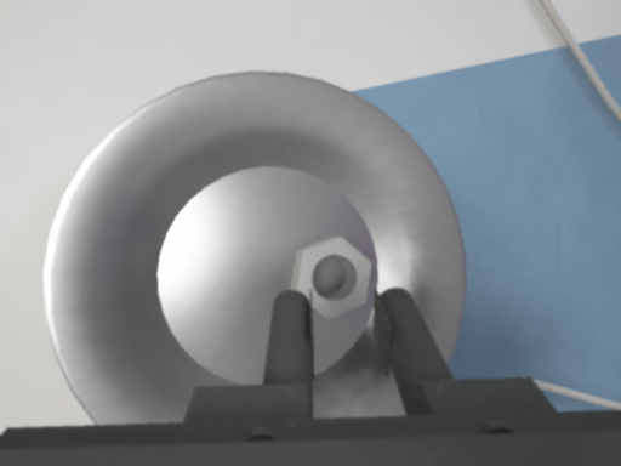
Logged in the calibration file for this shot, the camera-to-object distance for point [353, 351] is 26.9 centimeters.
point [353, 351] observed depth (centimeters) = 26.9
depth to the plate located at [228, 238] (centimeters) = 25.4
